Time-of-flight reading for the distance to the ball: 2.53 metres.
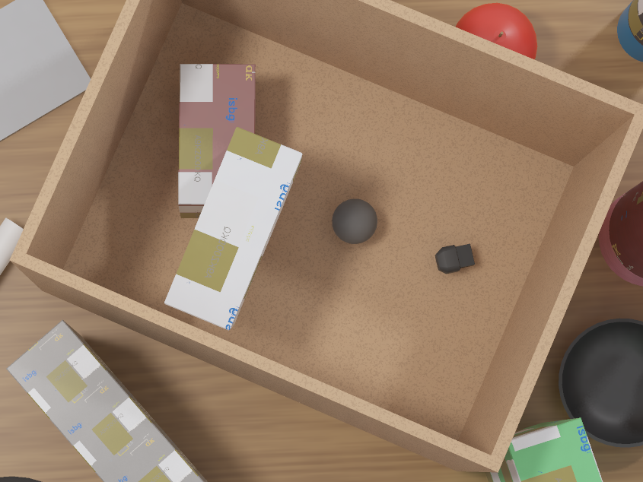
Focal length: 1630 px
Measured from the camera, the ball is 2.53 metres away.
